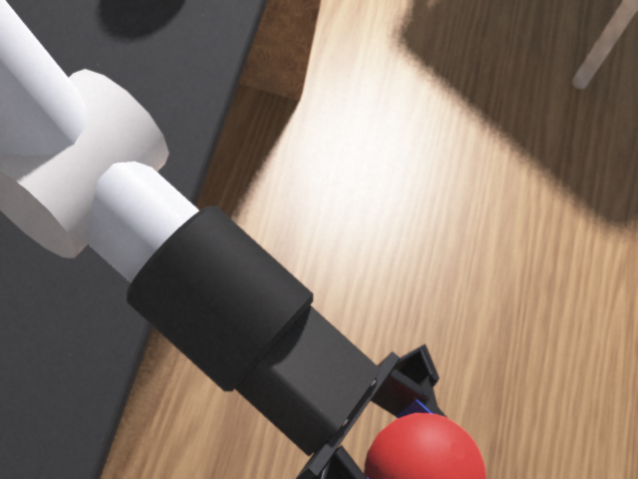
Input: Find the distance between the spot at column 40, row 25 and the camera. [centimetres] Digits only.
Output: 72.3
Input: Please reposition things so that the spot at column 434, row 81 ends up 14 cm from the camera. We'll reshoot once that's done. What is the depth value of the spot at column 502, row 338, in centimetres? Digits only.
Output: 146.1
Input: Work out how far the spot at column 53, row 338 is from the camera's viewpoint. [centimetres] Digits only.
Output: 61.5
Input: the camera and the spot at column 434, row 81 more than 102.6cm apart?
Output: yes
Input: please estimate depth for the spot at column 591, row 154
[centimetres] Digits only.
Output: 163.9
